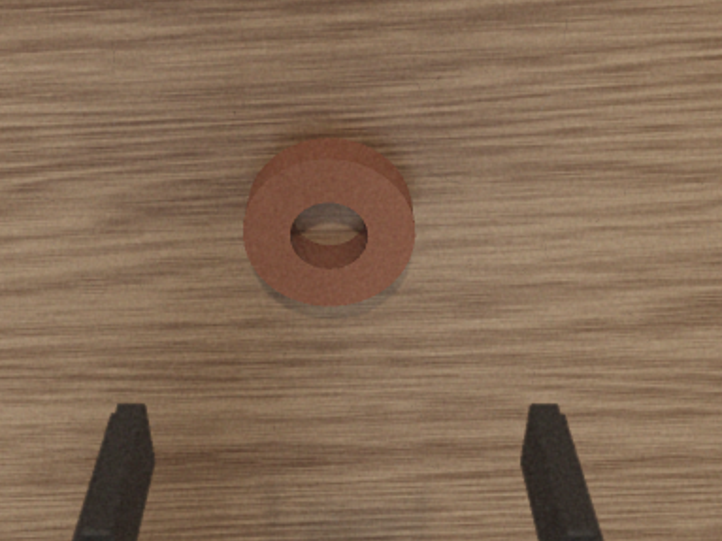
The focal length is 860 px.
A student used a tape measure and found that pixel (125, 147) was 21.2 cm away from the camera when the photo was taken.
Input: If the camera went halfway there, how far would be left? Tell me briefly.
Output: That comes to 10.6 cm.
